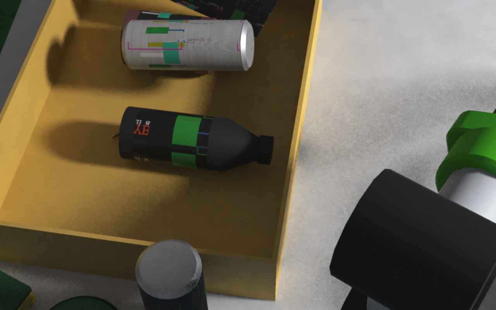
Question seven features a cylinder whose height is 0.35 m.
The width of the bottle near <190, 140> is 0.055 m.
